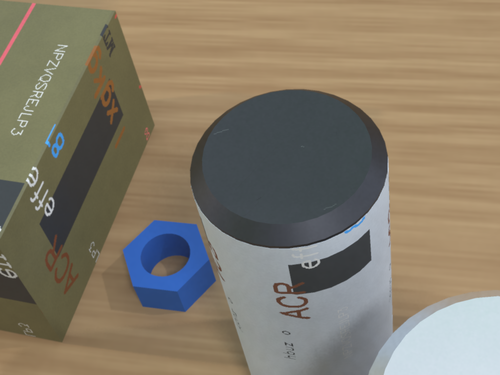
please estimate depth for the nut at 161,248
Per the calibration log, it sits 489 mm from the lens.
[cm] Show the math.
Depth: about 48.9 cm (from the question)
No estimate is needed, so the answer is 48.9 cm.
